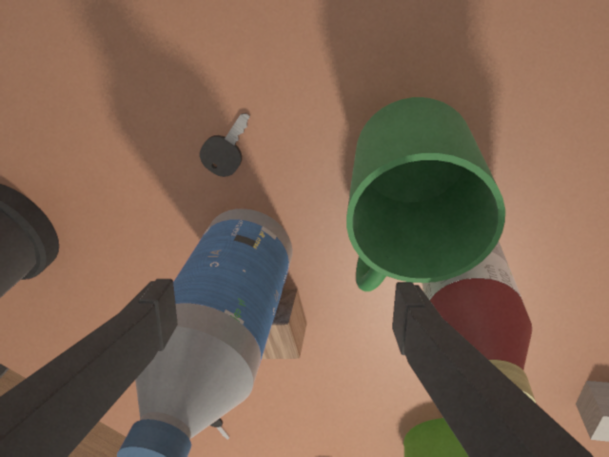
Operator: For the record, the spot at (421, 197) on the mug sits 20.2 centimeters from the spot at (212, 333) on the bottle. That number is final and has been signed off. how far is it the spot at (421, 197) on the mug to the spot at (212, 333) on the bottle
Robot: 20.2 centimeters.
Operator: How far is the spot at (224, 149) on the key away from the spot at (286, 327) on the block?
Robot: 17.7 centimeters.
